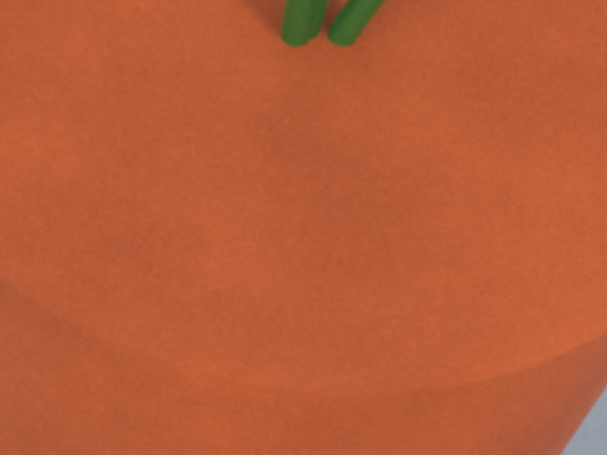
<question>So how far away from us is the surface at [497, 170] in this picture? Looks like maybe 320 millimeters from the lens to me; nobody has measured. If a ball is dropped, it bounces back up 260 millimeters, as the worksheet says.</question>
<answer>565 millimeters</answer>
